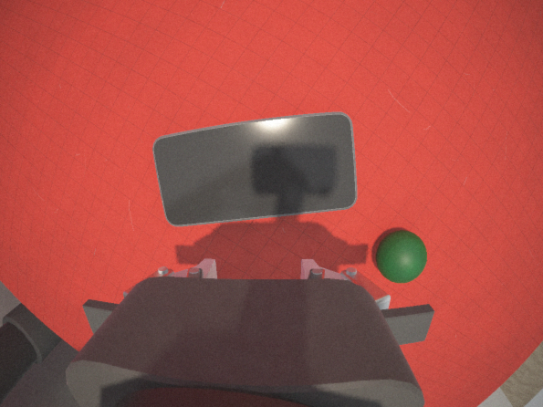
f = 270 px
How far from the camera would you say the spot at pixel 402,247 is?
17 cm
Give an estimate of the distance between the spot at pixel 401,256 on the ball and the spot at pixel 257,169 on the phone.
11 cm
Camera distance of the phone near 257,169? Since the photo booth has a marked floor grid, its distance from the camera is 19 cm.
19 cm
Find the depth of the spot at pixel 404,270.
17 cm
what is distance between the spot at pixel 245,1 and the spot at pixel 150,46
8 cm
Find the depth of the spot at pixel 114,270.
23 cm
